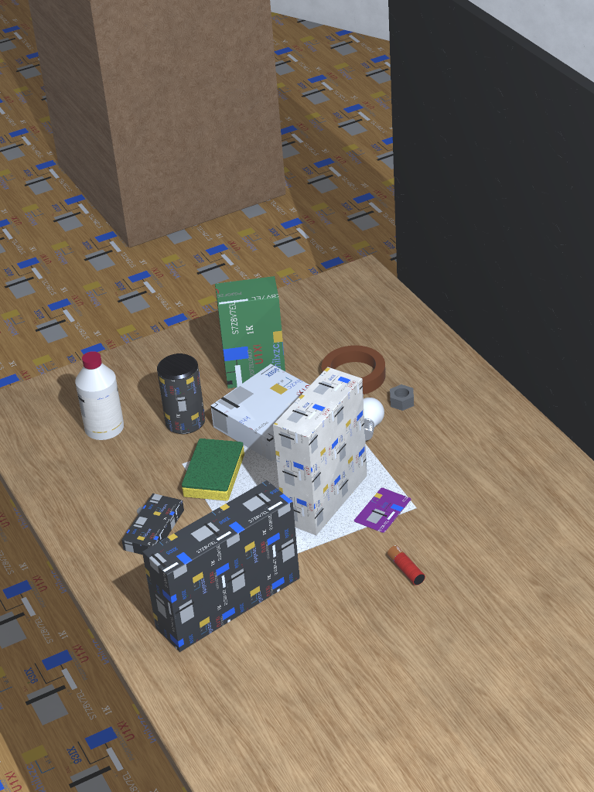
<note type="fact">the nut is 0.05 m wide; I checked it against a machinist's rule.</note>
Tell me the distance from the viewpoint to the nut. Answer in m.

3.49 m

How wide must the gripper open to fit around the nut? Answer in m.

0.05 m

